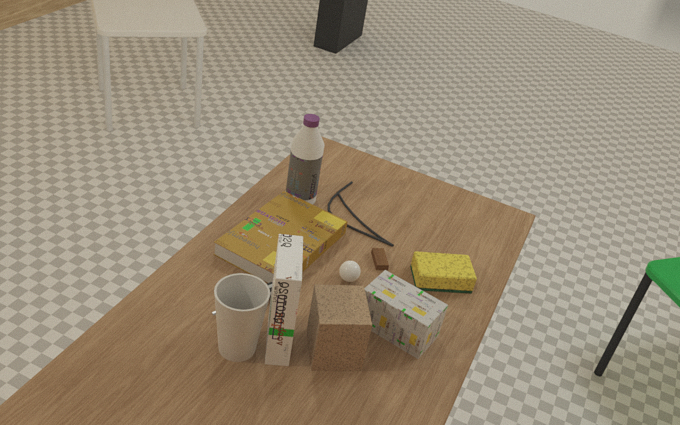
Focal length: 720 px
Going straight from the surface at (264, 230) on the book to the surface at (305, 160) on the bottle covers 160 millimetres.
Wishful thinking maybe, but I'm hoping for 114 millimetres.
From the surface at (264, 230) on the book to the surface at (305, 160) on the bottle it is 160 millimetres.
